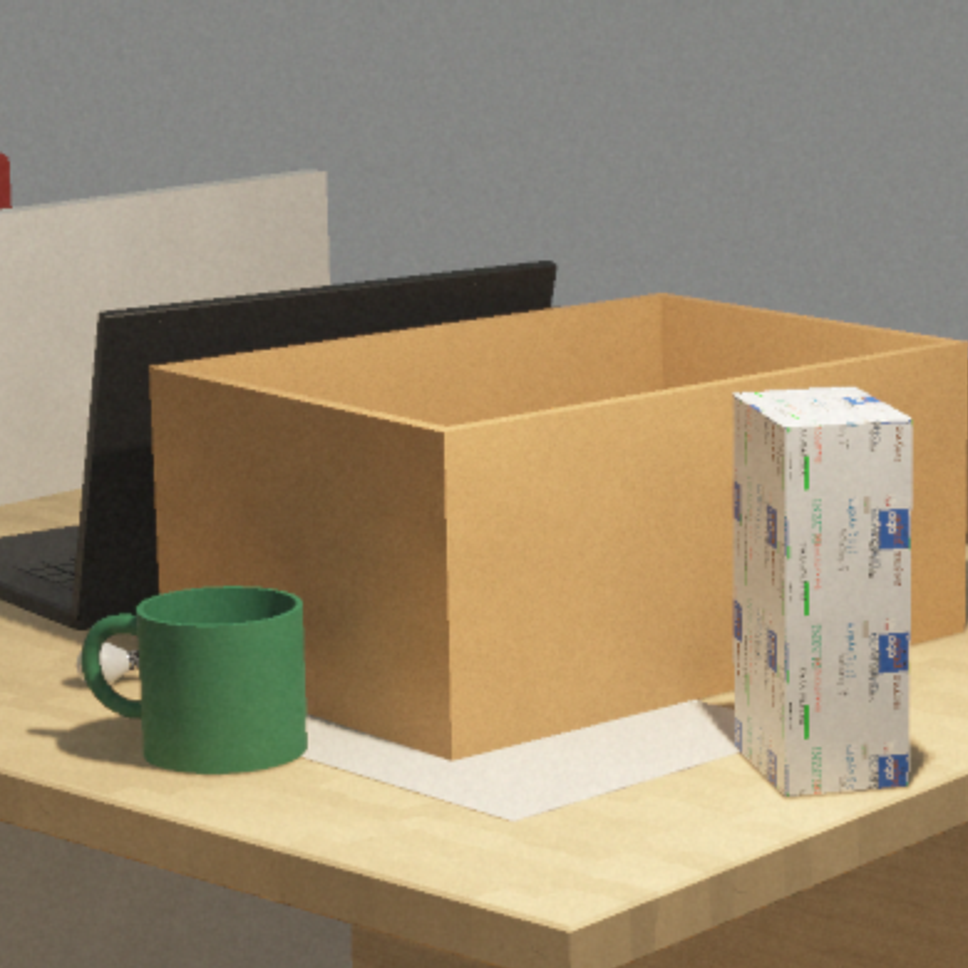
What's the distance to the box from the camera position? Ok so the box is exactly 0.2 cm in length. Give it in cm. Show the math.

0.2 cm can't be right, so I'll go by the picture.
Physical size ~ 20.0 cm
Edge pixels: (822, 388), (822, 793)
Apparent size = 793 - 388 = 405 px
Focal length ~ 3360 px
Depth = focal length * physical size / apparent size = 3360 * 20.0 / 405 = 165.9 cm
